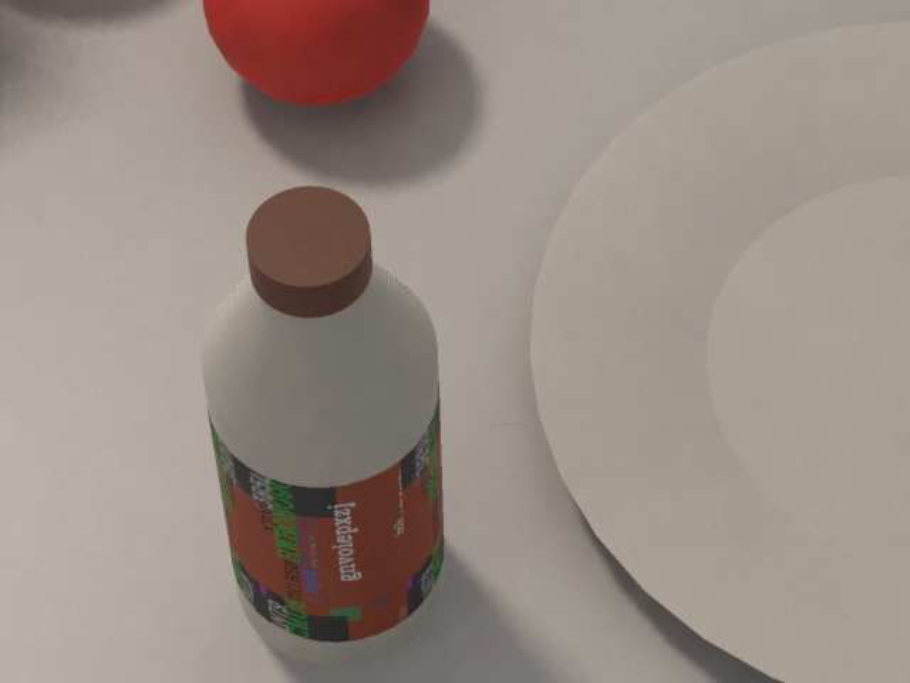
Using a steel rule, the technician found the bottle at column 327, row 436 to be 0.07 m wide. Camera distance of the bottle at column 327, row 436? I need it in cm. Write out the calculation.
Real size ~ 7.0 cm (given)
Endpoints: (211, 431), (440, 421)
Size in the image = sqrt((440 - 211)**2 + (431 - 421)**2) = 229 px
Focal length ~ 2740 px
Distance from the camera = focal length * real size / size in the image = 2740 * 7.0 / 229 = 83.8 cm
